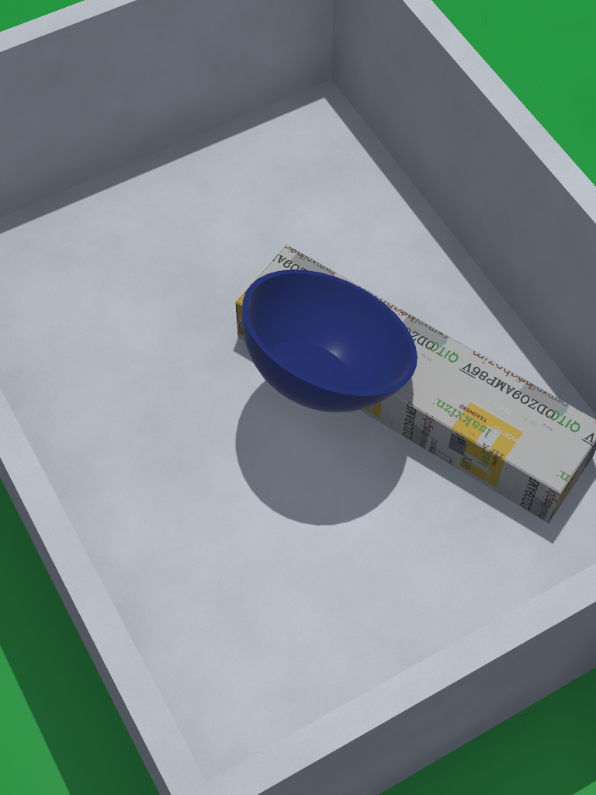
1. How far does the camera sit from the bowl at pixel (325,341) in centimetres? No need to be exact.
65 centimeters.
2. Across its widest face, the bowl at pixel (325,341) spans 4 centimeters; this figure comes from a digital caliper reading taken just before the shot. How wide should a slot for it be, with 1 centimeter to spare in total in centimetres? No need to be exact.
5 centimeters.
